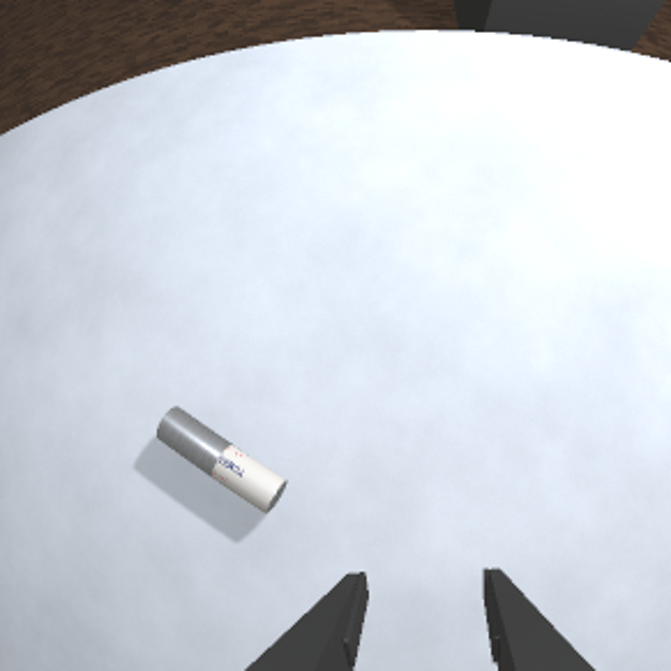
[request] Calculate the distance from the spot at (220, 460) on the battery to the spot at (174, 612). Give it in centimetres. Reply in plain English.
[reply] Estimated: 9.1 centimetres.
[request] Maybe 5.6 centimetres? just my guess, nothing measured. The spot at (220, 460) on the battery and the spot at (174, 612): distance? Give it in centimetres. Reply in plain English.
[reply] Roughly 9.1 centimetres.
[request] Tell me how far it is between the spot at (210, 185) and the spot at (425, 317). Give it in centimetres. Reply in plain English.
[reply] Estimated: 14.3 centimetres.
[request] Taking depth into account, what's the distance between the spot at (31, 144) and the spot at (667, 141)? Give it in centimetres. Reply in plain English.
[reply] About 44.3 centimetres apart.
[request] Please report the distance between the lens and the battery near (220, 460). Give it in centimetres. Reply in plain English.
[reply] Looks like 19.9 centimetres.
